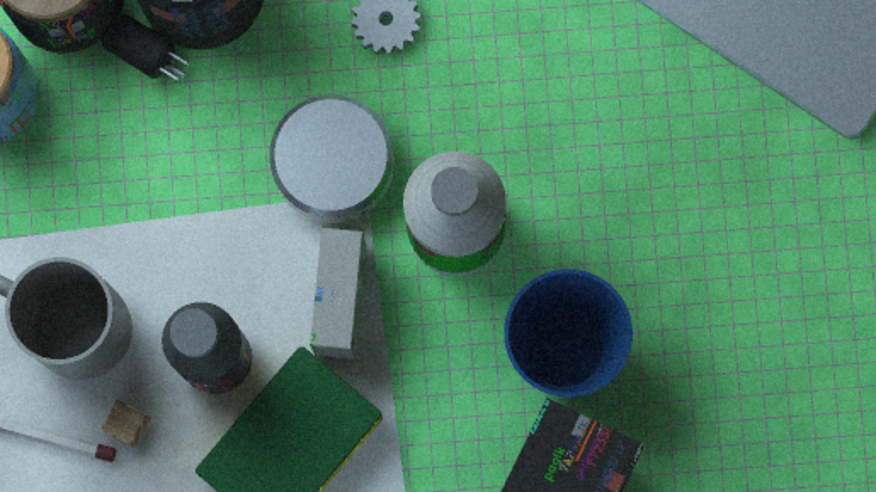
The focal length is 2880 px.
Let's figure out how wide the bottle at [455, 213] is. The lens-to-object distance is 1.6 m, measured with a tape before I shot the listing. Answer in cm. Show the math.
Depth ~ 160.0 cm (your figure)
Edge pixels: (405, 213), (504, 213)
Apparent size = 504 - 405 = 99 px
Physical size = depth * apparent size / focal length = 160.0 * 99 / 2880 = 5.5 cm
